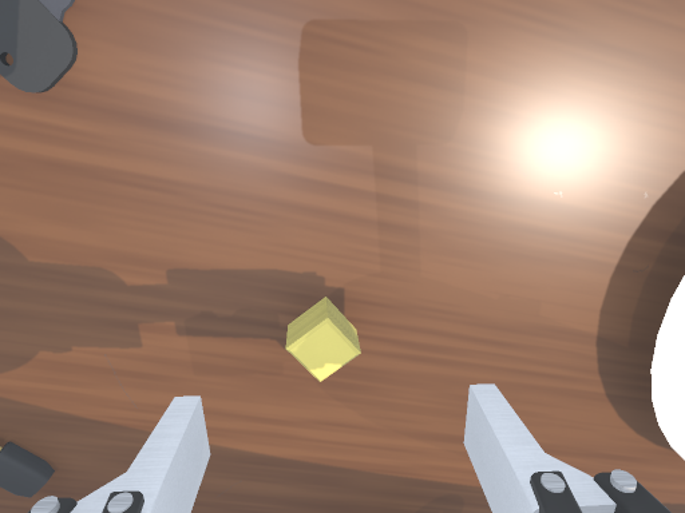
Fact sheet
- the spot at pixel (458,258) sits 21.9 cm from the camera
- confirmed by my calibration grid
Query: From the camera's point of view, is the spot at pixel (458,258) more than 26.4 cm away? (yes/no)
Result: no
